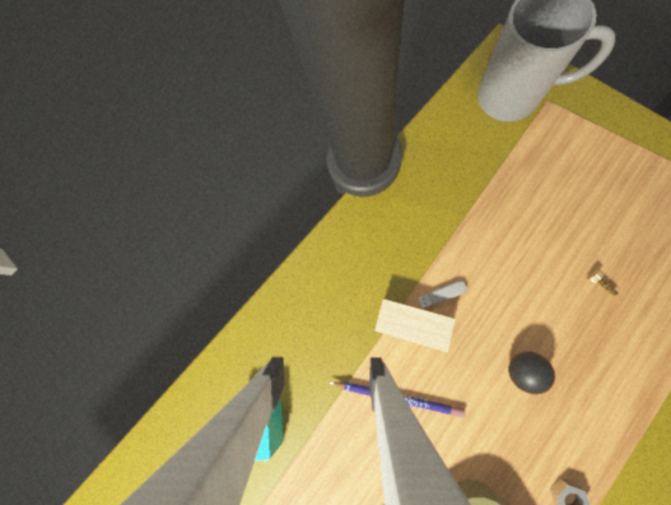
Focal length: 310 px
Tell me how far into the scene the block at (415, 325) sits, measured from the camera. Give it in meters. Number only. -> 0.318
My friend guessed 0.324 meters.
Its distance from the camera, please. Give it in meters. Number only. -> 0.318
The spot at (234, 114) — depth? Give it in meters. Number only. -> 1.344
